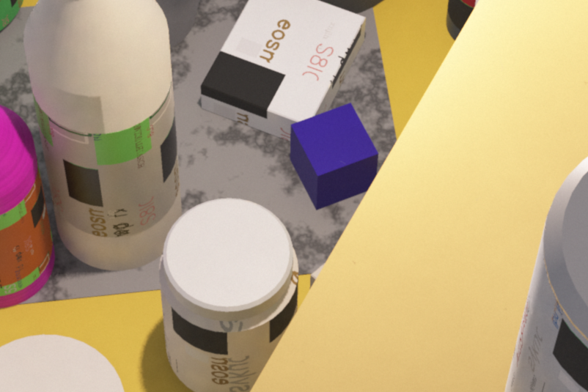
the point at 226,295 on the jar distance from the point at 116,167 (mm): 99
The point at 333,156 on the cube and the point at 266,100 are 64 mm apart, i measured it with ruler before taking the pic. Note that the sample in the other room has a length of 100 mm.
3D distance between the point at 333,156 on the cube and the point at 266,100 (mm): 64
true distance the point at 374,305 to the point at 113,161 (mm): 484
